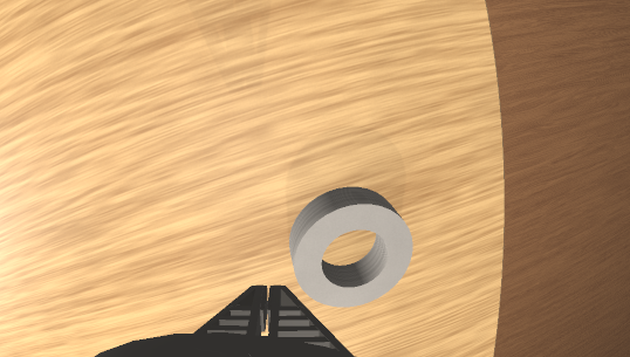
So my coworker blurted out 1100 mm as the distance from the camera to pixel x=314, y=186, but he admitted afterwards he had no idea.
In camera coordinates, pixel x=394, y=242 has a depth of 172 mm.
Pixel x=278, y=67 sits 153 mm from the camera.
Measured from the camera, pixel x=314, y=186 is 176 mm away.
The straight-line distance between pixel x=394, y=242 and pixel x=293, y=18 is 108 mm.
